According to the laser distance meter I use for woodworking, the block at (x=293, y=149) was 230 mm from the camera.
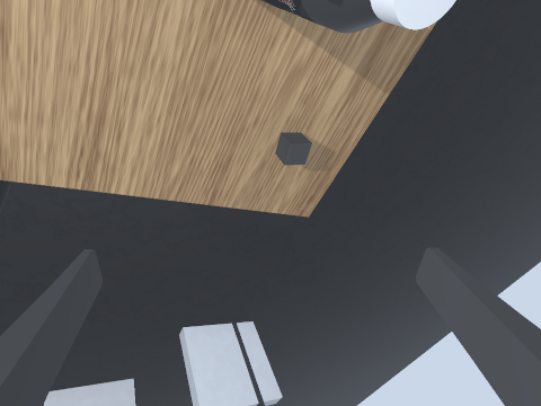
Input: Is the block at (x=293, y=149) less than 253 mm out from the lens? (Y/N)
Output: Y
